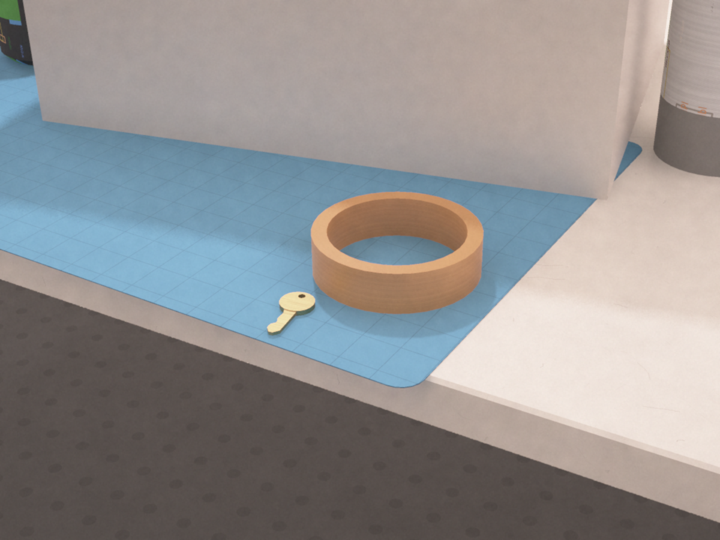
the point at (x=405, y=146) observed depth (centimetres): 72.2
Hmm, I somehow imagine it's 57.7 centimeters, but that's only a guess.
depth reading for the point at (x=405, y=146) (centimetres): 72.2
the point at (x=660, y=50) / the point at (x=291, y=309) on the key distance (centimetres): 47.2
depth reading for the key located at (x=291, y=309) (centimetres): 58.3
